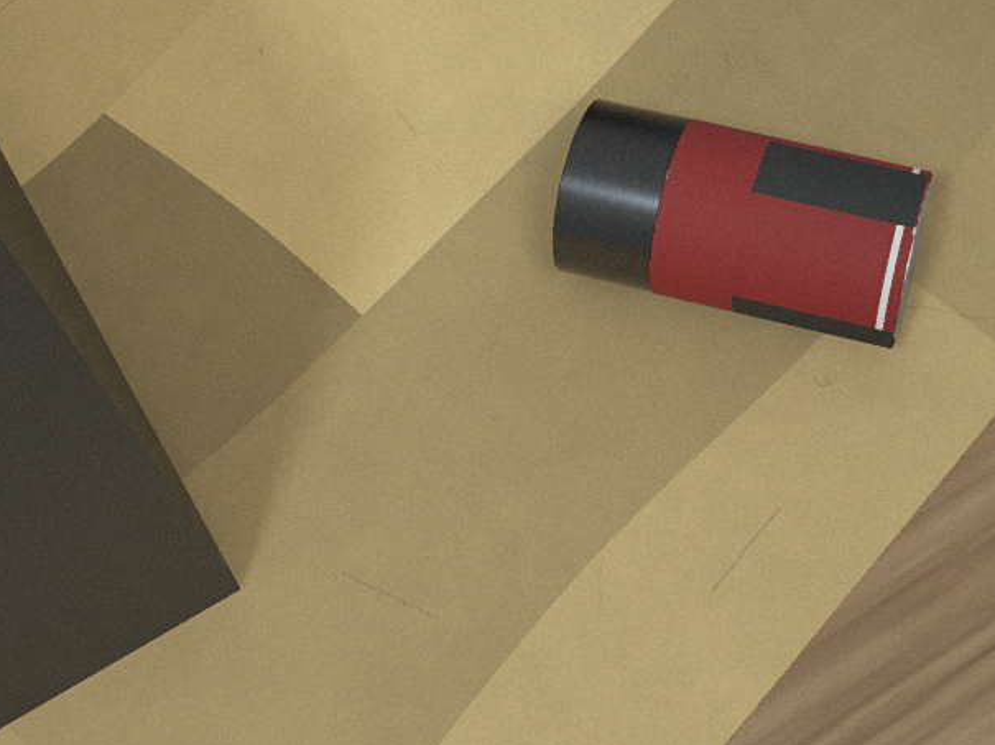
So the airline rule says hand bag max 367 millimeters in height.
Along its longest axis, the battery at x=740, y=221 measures 50 millimeters.
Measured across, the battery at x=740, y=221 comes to 25 millimeters.
